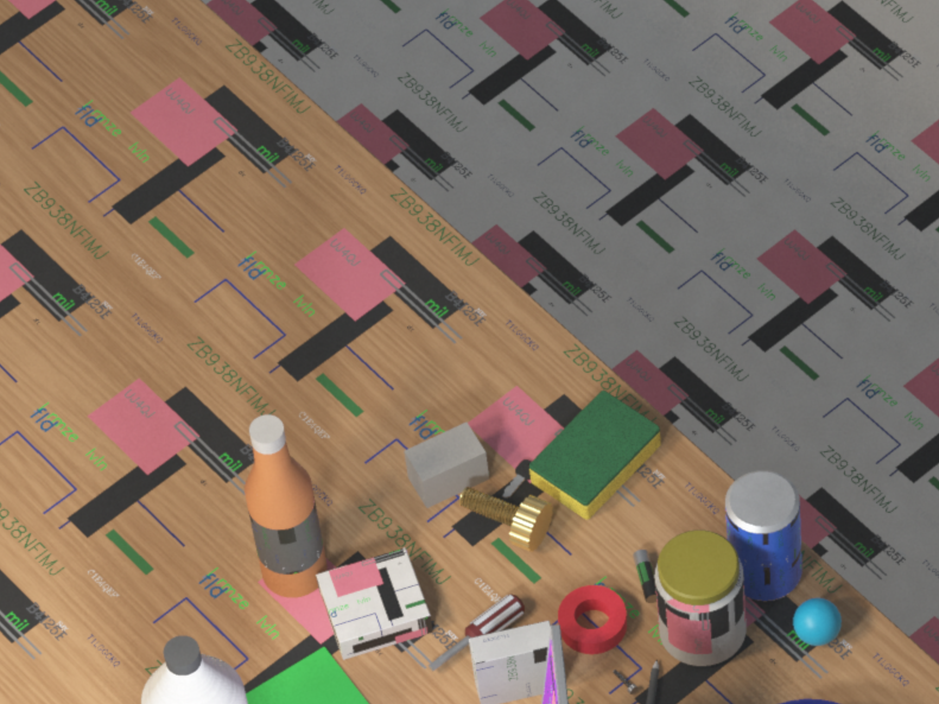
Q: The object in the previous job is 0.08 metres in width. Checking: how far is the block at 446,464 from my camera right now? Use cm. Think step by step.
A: Actual span ≈ 7.2 cm
Endpoints: (411, 481), (482, 448)
Apparent span = √((482 − 411)² + (481 − 448)²) = 78 px
Focal length ≈ 4830 px
Depth = focal length × actual span ÷ apparent span = 4830 × 7.2 ÷ 78 = 445.8 cm
